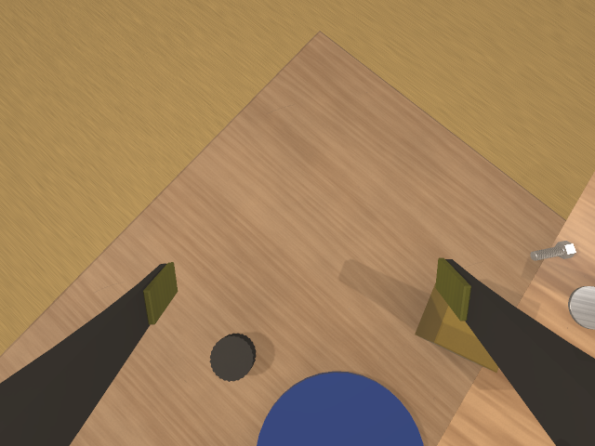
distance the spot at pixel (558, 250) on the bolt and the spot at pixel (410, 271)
3.5 in
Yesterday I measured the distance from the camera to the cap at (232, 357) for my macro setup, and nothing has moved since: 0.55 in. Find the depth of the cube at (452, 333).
7.2 in
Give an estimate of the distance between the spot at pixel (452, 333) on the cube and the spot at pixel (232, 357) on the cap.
4.7 in
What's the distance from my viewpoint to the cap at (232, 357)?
I think there's been a mix-up: it looks like 8 in, not 0.55 in.
